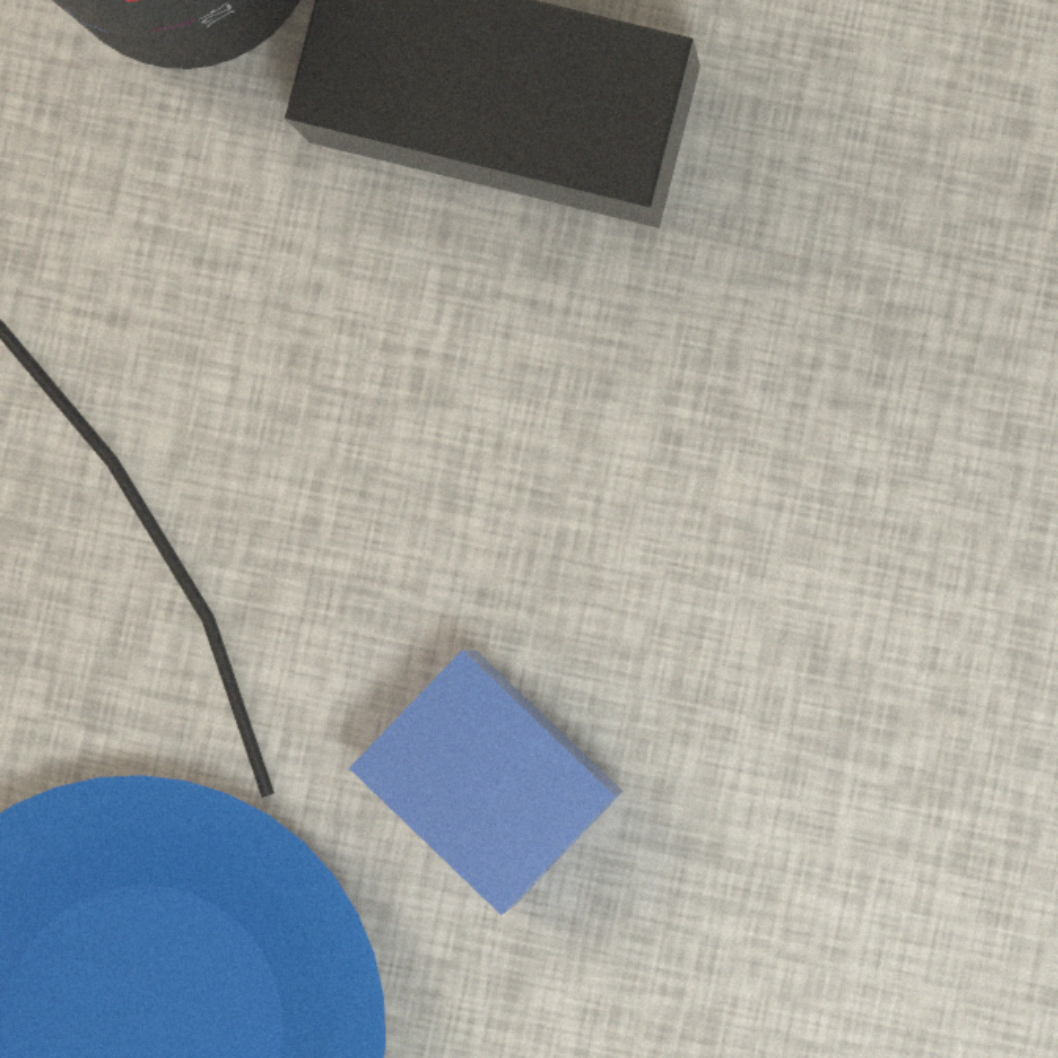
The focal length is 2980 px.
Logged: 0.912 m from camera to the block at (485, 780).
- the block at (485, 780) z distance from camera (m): 0.912
